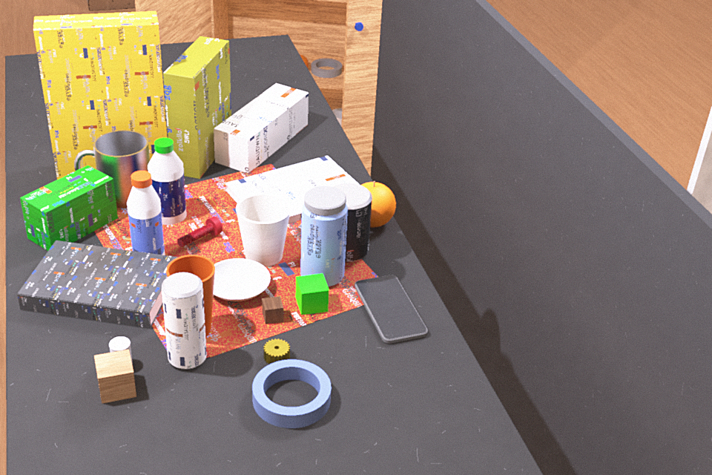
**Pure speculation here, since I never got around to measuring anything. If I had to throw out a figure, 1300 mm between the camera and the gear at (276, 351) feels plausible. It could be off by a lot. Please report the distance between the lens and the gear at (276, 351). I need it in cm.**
131.5cm

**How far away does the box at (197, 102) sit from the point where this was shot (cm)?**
162.1cm

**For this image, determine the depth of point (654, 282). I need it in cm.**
130.9cm

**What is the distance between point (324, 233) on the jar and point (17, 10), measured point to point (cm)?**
350cm

